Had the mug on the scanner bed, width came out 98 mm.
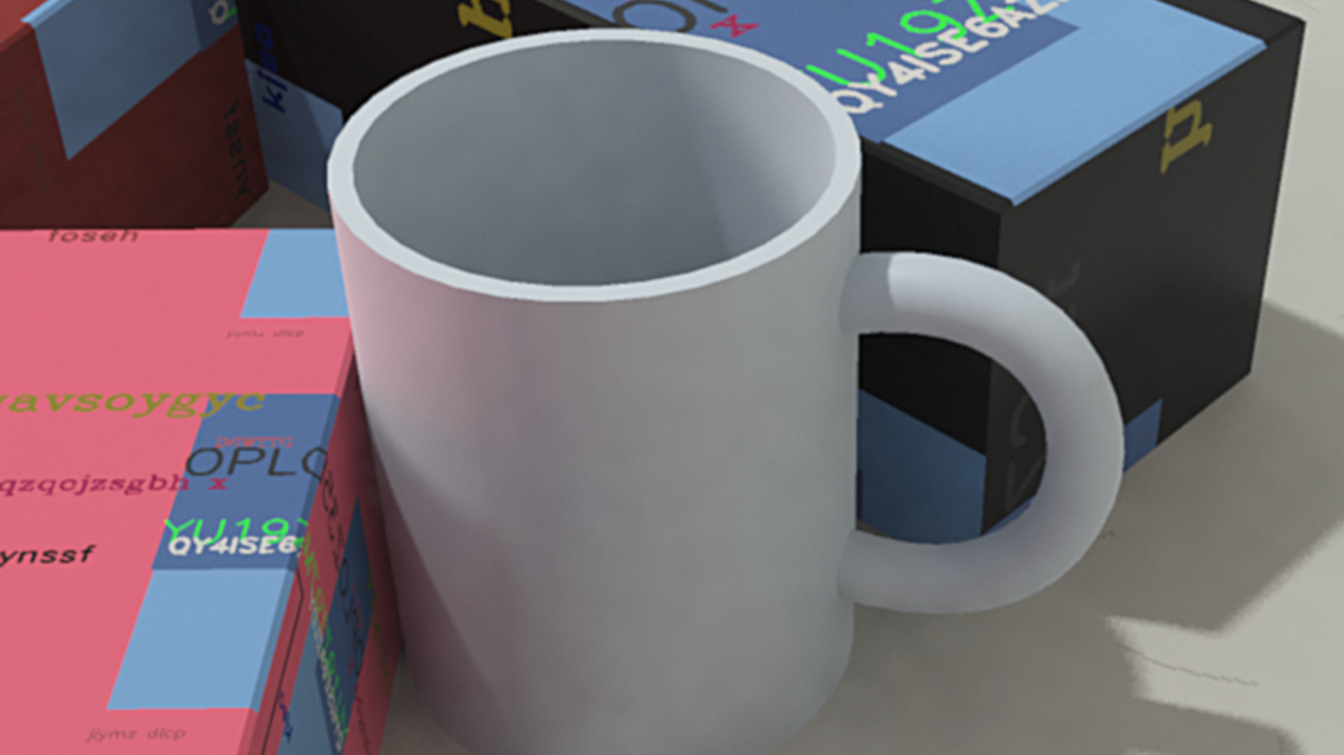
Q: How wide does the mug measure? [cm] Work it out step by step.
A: True size = 9.8 cm (given)
Answer: 9.8 cm
